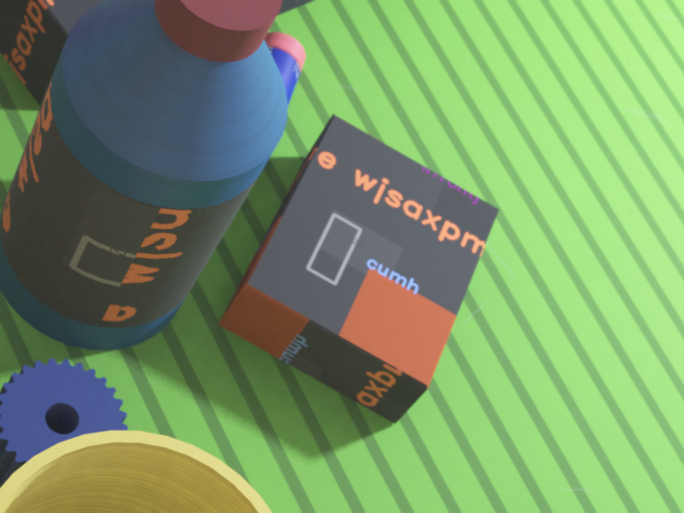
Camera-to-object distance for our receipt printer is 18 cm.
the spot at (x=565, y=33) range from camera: 65 cm.
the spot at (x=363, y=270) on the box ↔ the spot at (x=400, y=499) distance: 7 cm.
